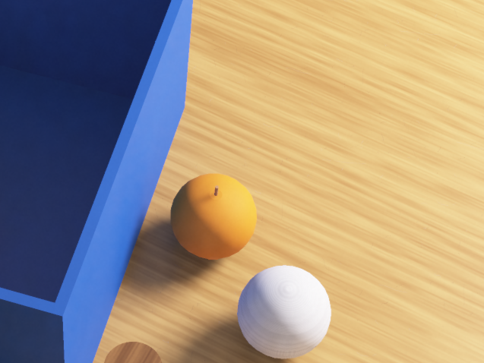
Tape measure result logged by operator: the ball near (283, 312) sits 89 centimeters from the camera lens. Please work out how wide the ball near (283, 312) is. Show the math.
Depth = 89.0 cm (your figure)
Endpoints: (237, 312), (330, 312)
Size in pixels = 330 − 237 = 93 px
Focal length ≈ 1540 px
True size = depth × size in pixels ÷ focal length = 89.0 × 93 ÷ 1540 = 5.4 cm
